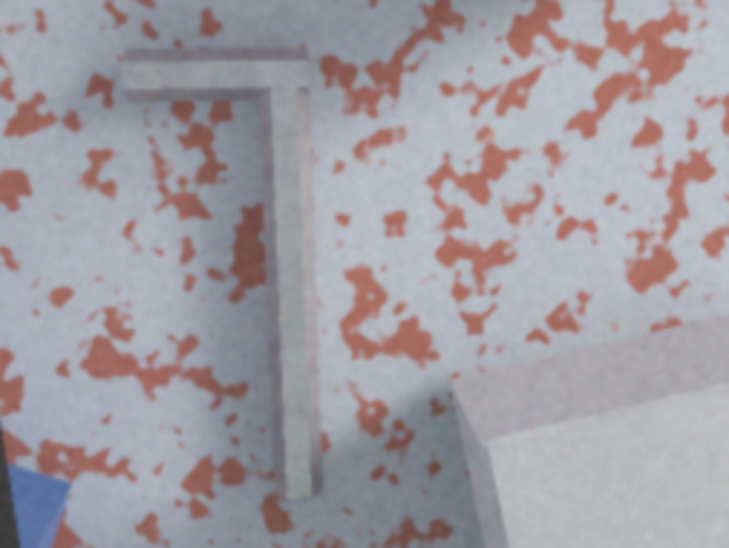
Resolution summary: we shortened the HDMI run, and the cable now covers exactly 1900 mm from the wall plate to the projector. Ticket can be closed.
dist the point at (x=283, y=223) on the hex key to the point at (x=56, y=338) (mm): 41
